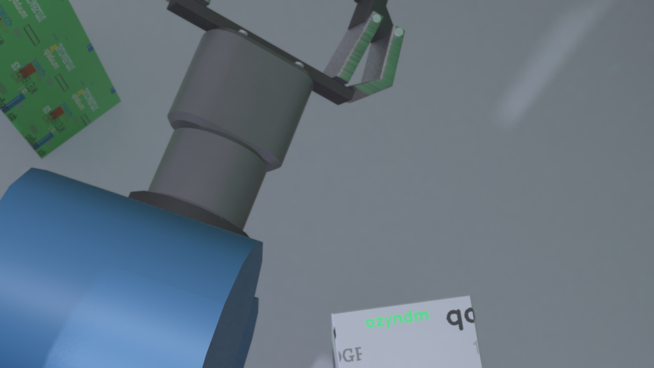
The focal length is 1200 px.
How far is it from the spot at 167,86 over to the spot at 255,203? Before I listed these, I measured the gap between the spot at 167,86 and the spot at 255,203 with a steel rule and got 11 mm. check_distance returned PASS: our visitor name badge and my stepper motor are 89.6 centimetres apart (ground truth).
It looks closer to 10.7 centimetres, so I'd double-check that 11 mm.
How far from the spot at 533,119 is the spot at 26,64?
34.9 centimetres
